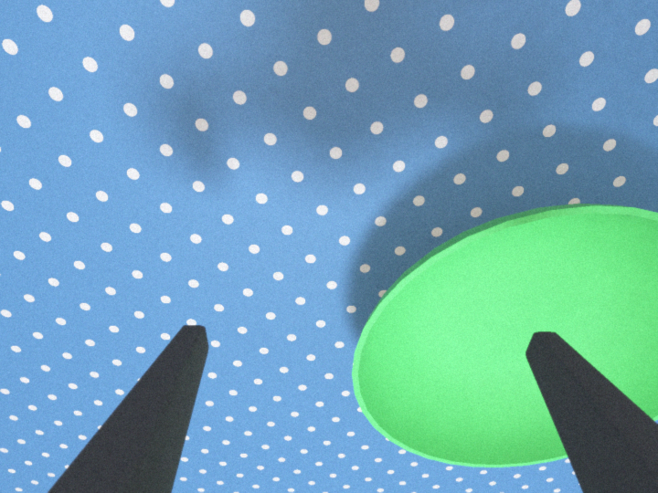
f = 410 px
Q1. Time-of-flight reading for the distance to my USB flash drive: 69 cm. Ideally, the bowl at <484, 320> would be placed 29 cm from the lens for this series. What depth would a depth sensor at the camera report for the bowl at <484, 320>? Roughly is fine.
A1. 23 cm

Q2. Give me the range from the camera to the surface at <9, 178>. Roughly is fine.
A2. 18 cm

